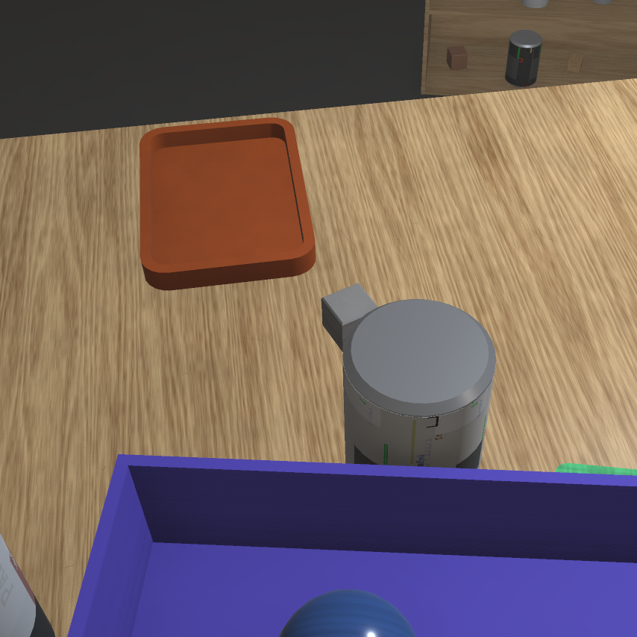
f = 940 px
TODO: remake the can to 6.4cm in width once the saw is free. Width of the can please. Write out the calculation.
Depth ~ 44.1 cm
Opposite edges: (343, 379), (492, 385)
Size in the image = sqrt((492 - 343)**2 + (385 - 379)**2) = 149 px
Physical size = depth * size in the image / focal length = 44.1 * 149 / 940 = 7.0 cm
